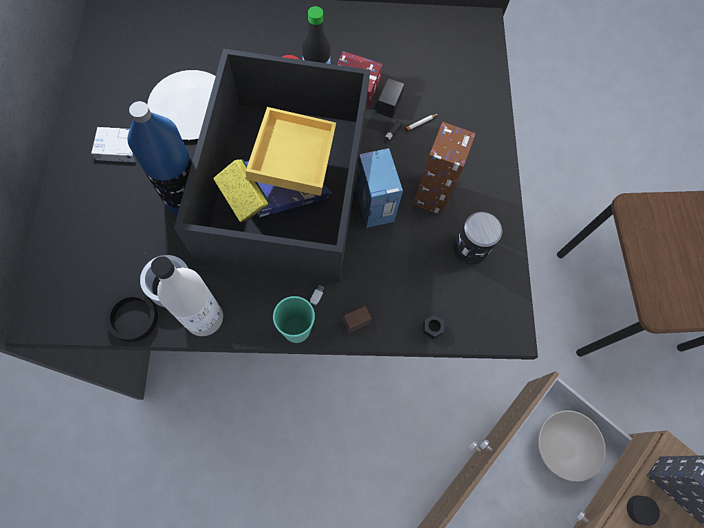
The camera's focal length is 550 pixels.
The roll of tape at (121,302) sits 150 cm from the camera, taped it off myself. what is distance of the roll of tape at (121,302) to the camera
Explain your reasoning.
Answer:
Distance = 150.0 cm (from the question)
There's nothing to calculate: the depth is 150.0 cm.
